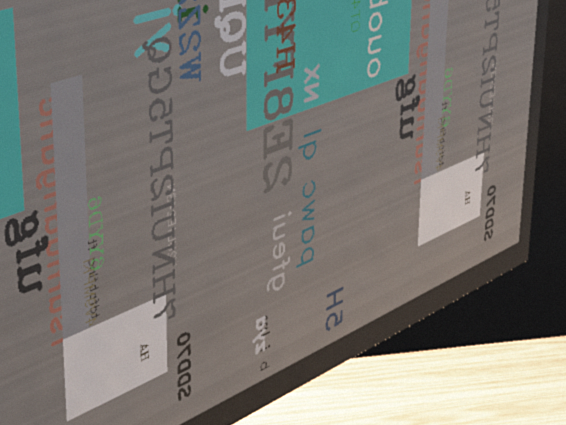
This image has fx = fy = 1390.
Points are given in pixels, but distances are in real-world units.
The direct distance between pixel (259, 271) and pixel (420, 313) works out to 102 mm.
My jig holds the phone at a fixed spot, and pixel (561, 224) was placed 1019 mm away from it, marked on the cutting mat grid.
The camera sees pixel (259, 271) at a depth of 427 mm.
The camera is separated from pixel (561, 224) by 1019 mm.
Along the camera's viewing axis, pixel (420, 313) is 507 mm out.
